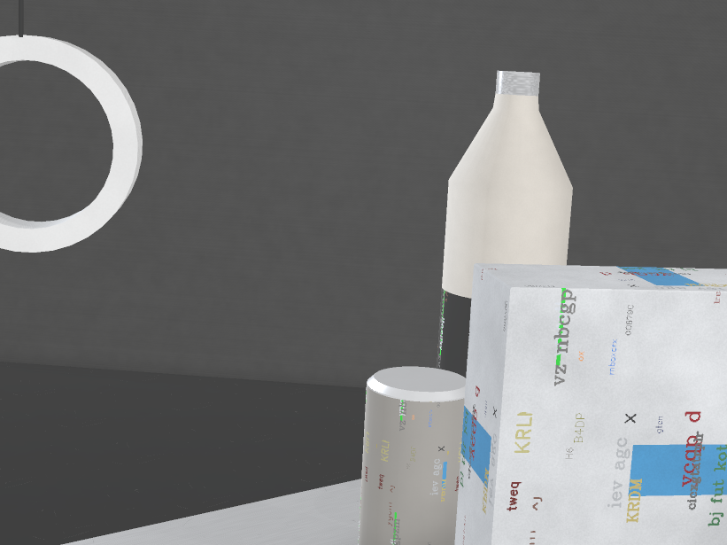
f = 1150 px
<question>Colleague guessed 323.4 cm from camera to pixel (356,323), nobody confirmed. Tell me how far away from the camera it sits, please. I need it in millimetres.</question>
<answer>Roughly 3753 millimetres from the viewpoint.</answer>
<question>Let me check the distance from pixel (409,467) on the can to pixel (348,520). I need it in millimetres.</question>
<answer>About 131 millimetres.</answer>
